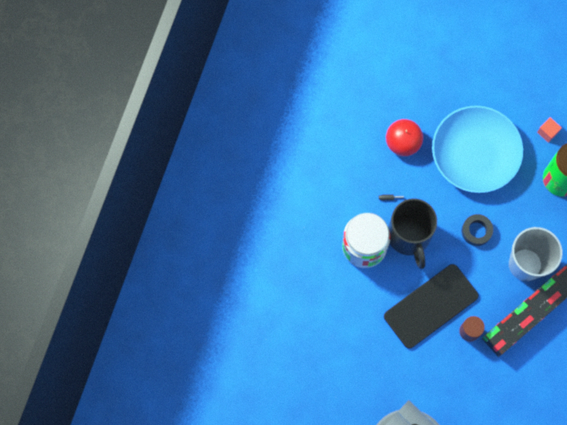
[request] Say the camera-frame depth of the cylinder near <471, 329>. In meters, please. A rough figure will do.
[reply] The scene depth at the cylinder near <471, 329> is 2 m.
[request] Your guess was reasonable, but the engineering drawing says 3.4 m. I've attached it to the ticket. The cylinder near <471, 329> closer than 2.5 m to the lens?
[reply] No
